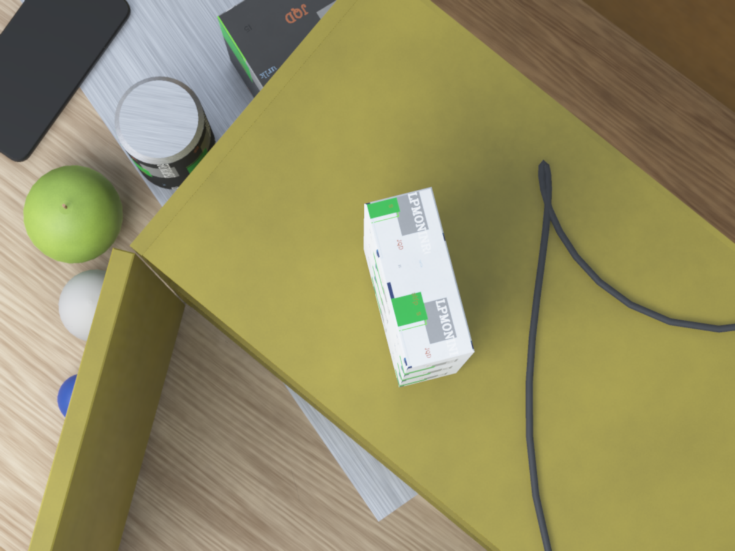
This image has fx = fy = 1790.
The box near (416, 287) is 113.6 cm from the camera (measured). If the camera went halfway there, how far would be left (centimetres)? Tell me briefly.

Going by the figure you gave, it's 56.8 cm.

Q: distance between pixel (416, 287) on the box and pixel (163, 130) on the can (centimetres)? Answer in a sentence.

The 3D distance between pixel (416, 287) on the box and pixel (163, 130) on the can comes to 55.4 cm.

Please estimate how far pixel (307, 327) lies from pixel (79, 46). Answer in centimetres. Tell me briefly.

The 3D distance between pixel (307, 327) and pixel (79, 46) comes to 55.7 cm.

